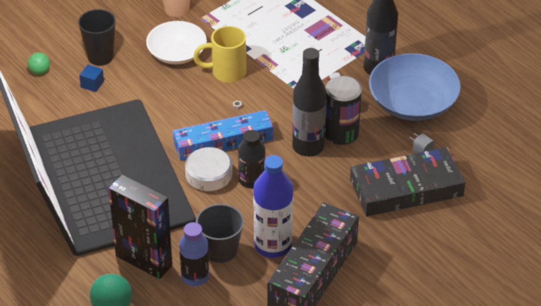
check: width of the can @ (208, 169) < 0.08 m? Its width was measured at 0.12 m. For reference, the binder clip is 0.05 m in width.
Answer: Nope
